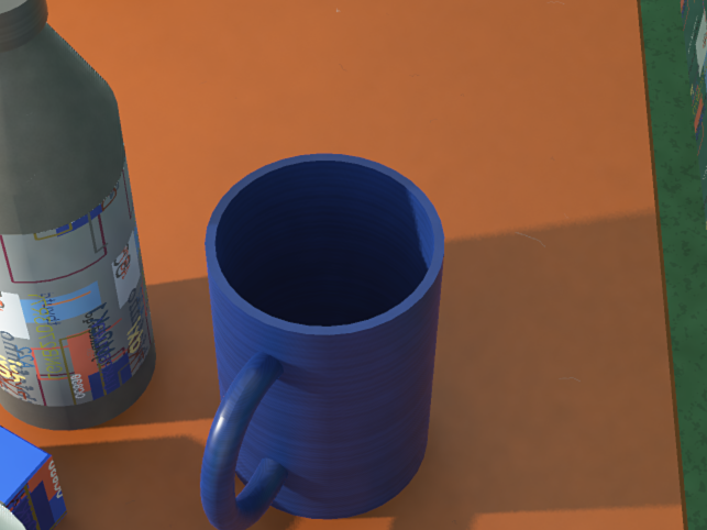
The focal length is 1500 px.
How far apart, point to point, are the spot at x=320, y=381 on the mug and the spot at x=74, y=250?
8.5cm.
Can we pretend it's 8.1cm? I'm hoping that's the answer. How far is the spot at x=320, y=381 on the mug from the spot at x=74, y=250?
8.5cm.
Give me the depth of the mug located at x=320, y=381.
43.4cm.
